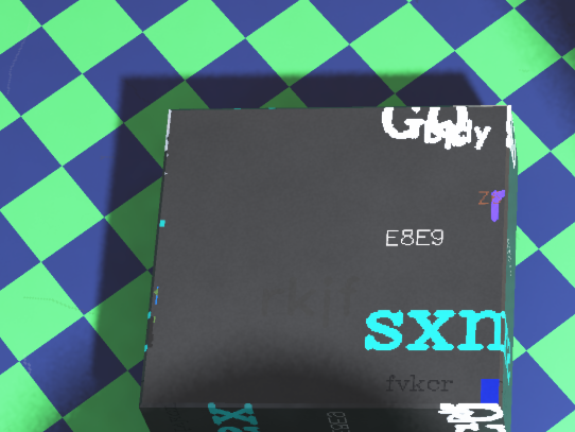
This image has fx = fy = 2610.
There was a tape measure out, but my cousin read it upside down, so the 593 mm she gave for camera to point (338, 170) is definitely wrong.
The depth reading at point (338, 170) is 609 mm.
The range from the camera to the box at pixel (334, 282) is 596 mm.
